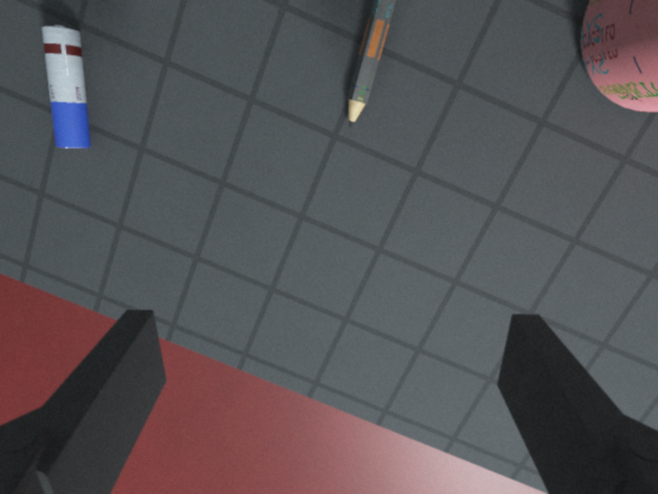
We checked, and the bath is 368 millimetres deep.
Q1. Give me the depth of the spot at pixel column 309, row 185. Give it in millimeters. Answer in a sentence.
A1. The range from the camera to the spot at pixel column 309, row 185 is 211 millimetres.

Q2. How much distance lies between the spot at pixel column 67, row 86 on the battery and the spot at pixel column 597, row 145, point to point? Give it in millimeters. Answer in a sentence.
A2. The distance from the spot at pixel column 67, row 86 on the battery to the spot at pixel column 597, row 145 is 235 millimetres.

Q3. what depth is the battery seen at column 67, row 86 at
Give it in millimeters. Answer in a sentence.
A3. The camera is separated from the battery seen at column 67, row 86 by 193 millimetres.

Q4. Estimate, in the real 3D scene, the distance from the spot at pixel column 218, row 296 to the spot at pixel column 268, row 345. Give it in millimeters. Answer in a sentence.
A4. The vector from the spot at pixel column 218, row 296 to the spot at pixel column 268, row 345 has a length of 37 millimetres.

